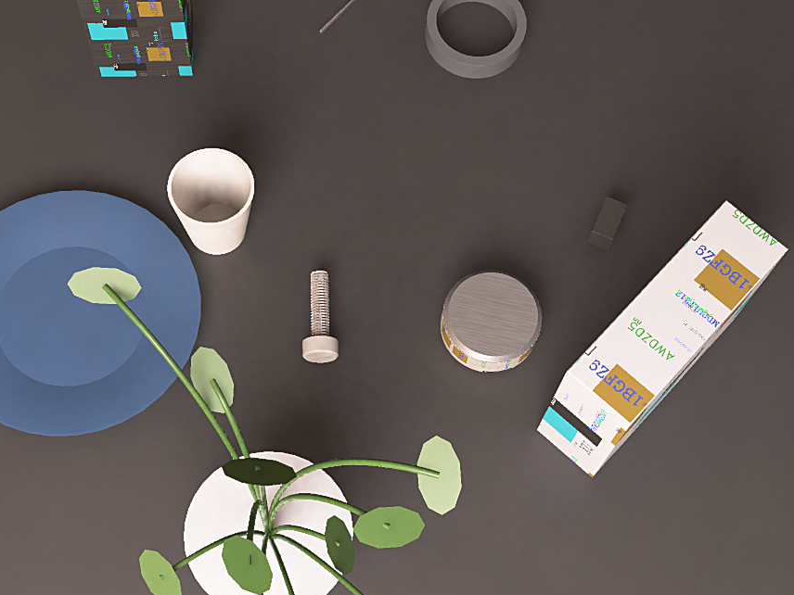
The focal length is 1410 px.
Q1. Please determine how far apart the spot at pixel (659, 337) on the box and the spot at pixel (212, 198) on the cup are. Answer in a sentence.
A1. A string stretched from the spot at pixel (659, 337) on the box to the spot at pixel (212, 198) on the cup would measure 42.3 cm.

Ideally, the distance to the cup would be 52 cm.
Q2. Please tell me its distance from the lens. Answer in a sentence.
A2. The distance between the lens and the cup is 125.6 cm.

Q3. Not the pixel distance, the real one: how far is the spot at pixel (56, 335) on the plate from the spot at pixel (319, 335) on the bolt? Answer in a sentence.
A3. Between the spot at pixel (56, 335) on the plate and the spot at pixel (319, 335) on the bolt, the distance is 22.9 cm.

